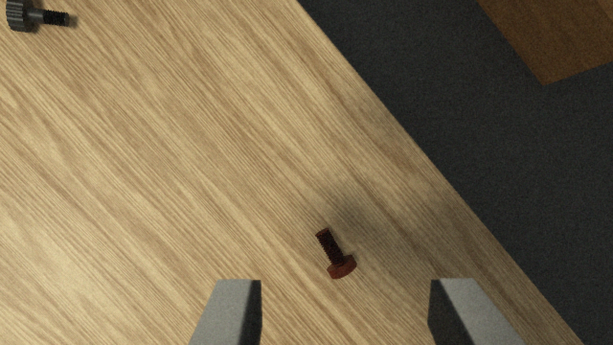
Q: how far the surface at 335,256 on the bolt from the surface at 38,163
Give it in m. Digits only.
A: 0.219
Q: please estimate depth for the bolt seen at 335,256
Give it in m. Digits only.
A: 0.341
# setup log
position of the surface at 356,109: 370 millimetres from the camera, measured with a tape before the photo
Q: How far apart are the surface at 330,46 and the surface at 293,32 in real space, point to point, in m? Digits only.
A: 0.033
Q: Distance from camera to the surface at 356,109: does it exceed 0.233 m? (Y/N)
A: Y.
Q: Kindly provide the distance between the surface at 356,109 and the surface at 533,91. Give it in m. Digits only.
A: 1.407
